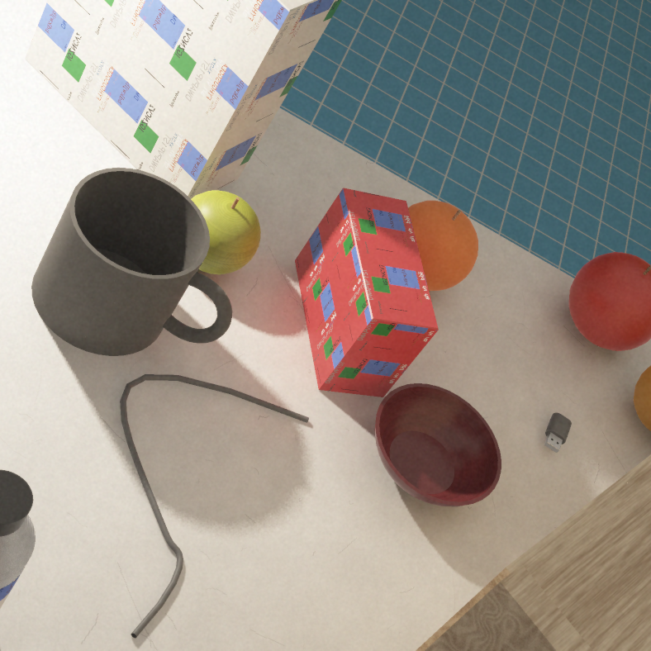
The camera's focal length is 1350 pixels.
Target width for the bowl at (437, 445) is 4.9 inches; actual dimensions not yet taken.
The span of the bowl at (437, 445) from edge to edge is 3.6 inches.
